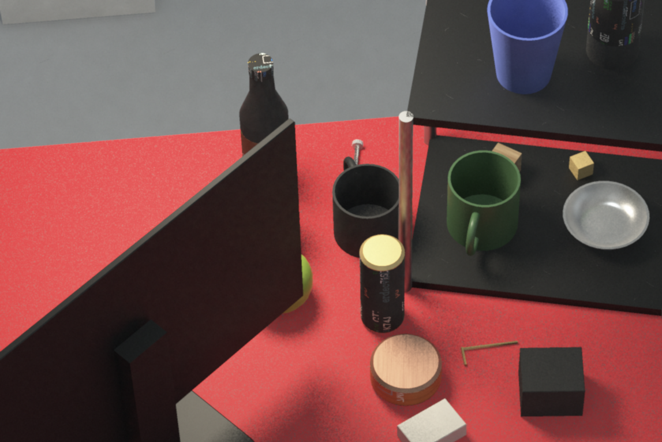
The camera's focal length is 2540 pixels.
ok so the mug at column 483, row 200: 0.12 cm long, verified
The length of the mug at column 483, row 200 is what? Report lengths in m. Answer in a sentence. 0.12 cm can't be right. It looks like about 0.12 m.
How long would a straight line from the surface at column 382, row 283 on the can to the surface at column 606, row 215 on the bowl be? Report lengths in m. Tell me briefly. About 0.34 m.
